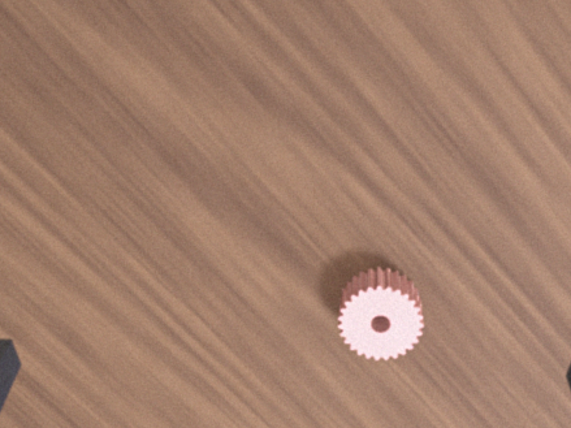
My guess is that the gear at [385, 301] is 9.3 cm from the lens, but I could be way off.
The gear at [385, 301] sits 19.3 cm from the camera.
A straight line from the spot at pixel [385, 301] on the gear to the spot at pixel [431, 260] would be 2 cm long.
